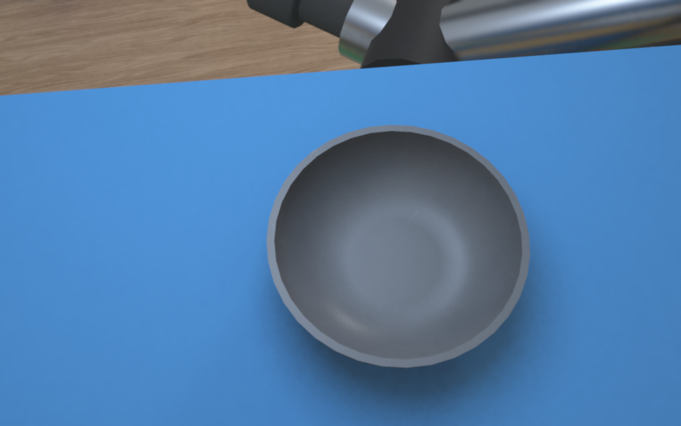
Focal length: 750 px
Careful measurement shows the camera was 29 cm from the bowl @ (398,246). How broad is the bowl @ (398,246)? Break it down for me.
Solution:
Depth = 29.0 cm (your figure)
Edges: (273, 279), (524, 213)
Size in pixels = √((524 − 273)² + (279 − 213)²) = 260 px
Real size = depth × size in pixels / focal length = 29.0 × 260 / 750 = 10.1 cm
